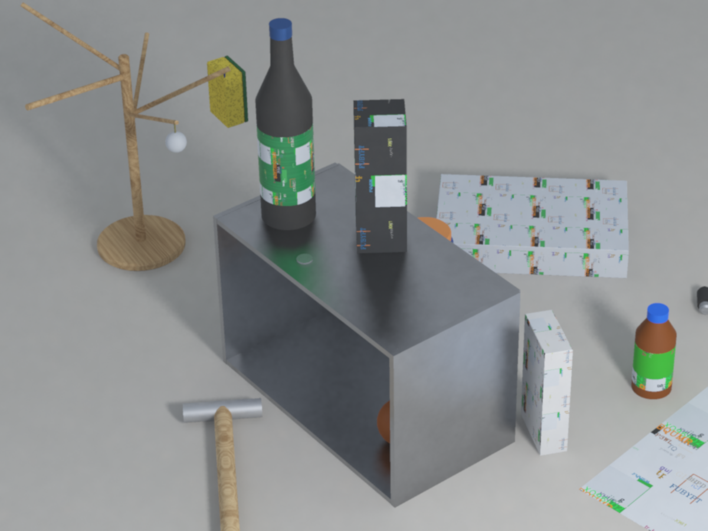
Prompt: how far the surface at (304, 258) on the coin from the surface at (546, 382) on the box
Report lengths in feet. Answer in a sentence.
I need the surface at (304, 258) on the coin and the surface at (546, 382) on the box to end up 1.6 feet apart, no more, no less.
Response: Measured point to point, the surface at (304, 258) on the coin and the surface at (546, 382) on the box are 1.2 feet apart.

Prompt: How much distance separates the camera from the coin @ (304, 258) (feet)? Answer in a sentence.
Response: The coin @ (304, 258) has a depth from the camera of 9.1 feet.

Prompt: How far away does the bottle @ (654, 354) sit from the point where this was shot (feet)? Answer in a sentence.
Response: Relative to the camera, the bottle @ (654, 354) sits at a depth of 9.5 feet.

